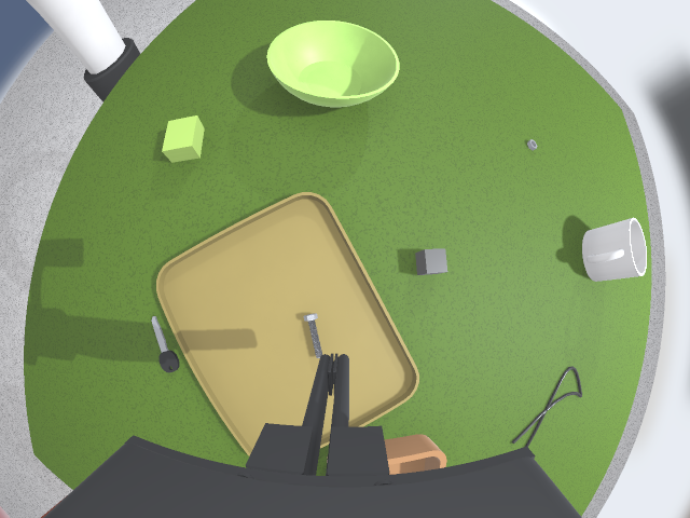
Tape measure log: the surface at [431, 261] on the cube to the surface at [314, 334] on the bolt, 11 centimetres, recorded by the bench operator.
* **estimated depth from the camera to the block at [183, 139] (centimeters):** 19.2
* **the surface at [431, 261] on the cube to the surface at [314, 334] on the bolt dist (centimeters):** 11
